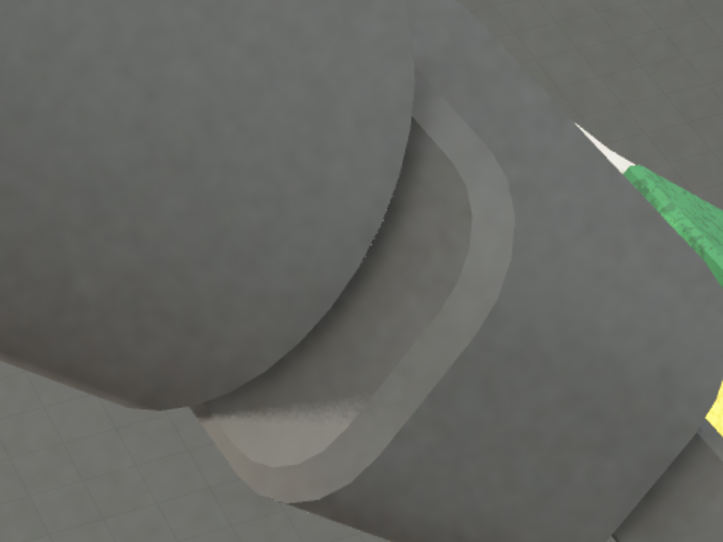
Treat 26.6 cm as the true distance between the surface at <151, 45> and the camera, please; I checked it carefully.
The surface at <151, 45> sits 26.6 cm from the camera.
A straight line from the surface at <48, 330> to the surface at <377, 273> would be 3.2 cm long.
